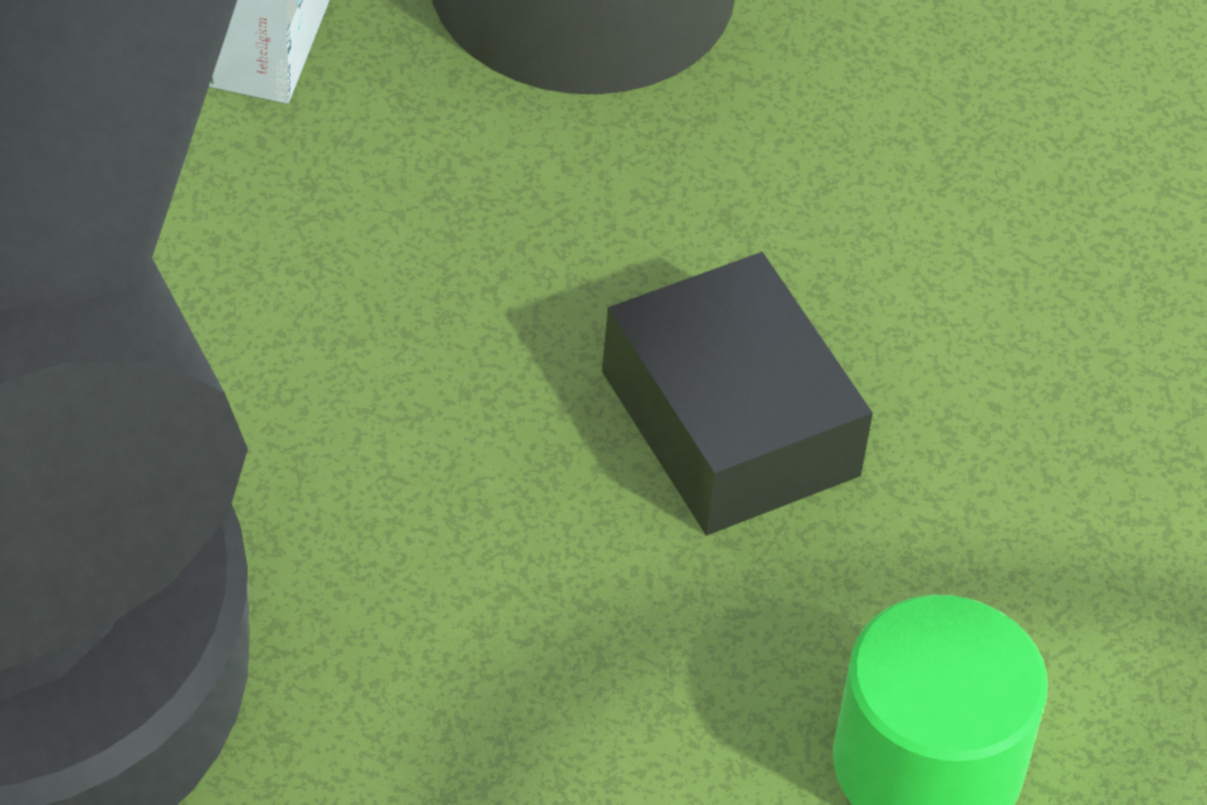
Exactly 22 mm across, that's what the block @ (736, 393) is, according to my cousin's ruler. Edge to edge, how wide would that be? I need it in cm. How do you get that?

Actual size = 2.2 cm (your figure)
No estimate is needed, so the answer is 2.2 cm.
